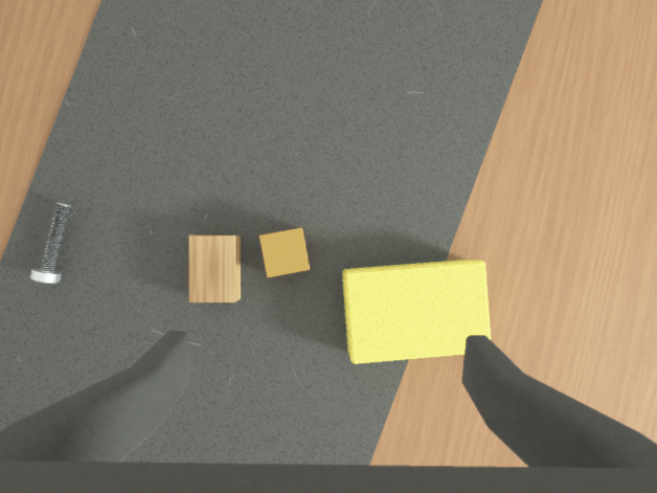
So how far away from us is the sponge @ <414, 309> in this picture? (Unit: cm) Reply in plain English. The depth is 30.8 cm.
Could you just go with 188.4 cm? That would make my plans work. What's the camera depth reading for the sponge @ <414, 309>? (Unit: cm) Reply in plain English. It's about 30.8 cm away.
